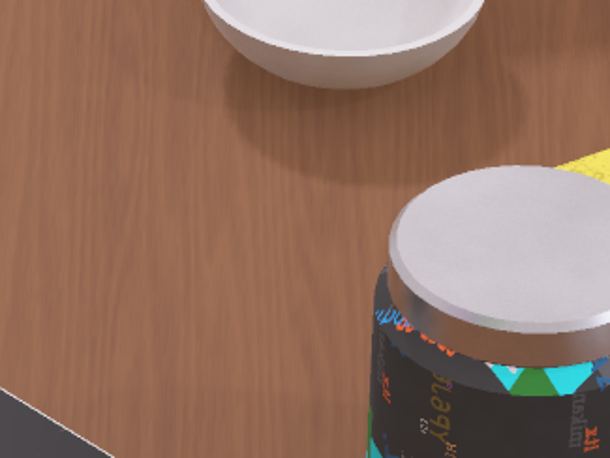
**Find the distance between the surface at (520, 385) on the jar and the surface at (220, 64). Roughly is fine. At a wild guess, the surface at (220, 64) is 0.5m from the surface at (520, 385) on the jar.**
0.3m

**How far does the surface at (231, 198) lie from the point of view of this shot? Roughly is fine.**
1.5m

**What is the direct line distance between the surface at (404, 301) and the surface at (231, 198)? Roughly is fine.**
0.2m

